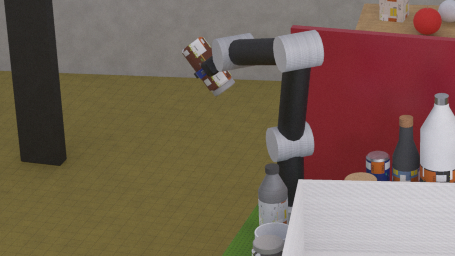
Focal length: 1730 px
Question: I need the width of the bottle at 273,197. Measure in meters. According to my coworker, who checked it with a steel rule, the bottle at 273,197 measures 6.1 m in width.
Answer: It looks closer to 0.06 m, so I'd double-check that 6.1 m.

